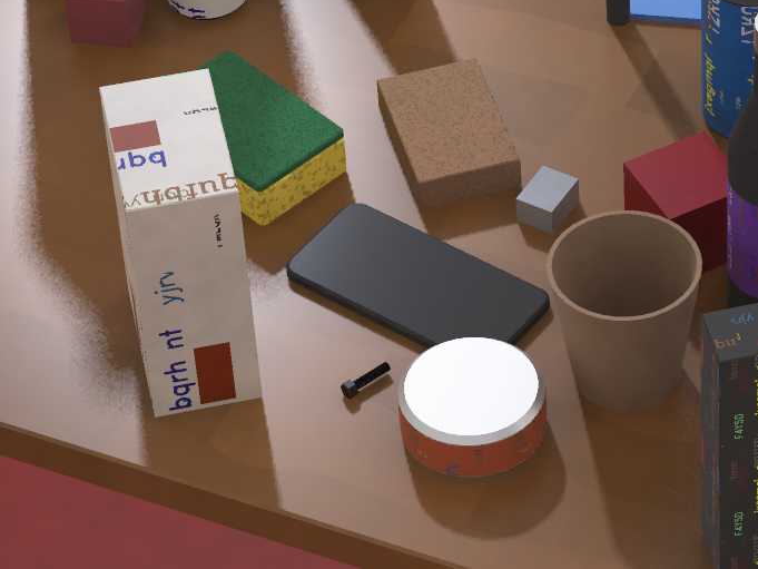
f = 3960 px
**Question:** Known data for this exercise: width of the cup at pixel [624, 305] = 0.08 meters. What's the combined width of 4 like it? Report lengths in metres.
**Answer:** 0.32 meters

